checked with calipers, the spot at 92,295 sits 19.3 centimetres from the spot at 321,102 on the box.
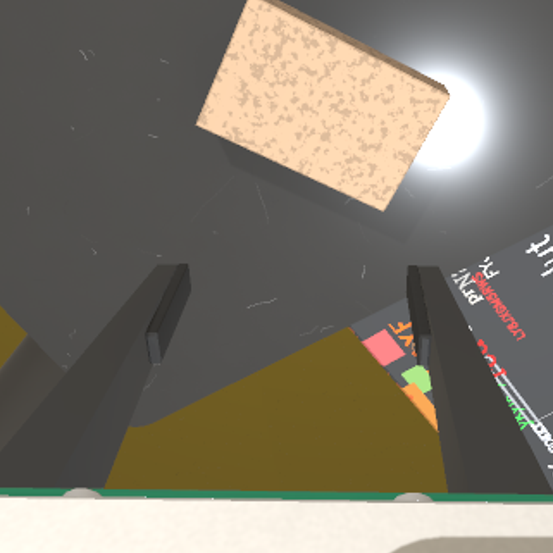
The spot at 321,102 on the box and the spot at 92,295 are 19.3 centimetres apart.
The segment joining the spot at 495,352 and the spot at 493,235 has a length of 8.4 centimetres.
